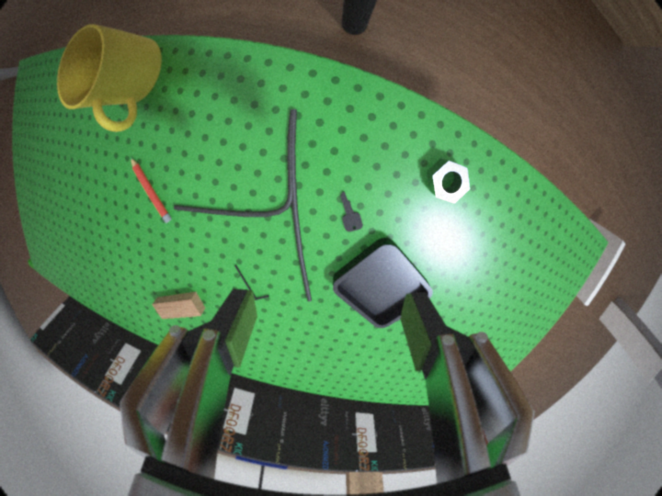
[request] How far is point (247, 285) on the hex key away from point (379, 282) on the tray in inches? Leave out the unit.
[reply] 6.5
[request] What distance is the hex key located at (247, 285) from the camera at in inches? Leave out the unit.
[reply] 12.2
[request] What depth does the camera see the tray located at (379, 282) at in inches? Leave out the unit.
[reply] 12
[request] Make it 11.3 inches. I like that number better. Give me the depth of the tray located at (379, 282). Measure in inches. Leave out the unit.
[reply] 12
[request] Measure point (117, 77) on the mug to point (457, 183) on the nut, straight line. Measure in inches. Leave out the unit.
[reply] 13.9
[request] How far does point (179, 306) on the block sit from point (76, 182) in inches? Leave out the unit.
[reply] 10.3
